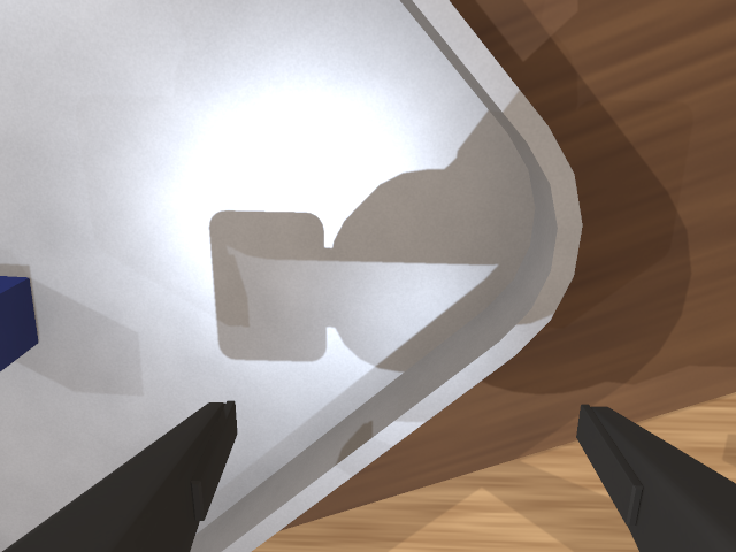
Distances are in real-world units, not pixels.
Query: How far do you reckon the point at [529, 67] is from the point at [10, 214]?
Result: They're about 160 millimetres apart.
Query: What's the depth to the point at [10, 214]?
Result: Around 178 millimetres.
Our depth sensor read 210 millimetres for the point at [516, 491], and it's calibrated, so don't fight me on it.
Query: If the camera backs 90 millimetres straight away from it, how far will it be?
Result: That comes to 300 millimetres.
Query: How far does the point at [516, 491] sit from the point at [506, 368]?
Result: I get 51 millimetres.
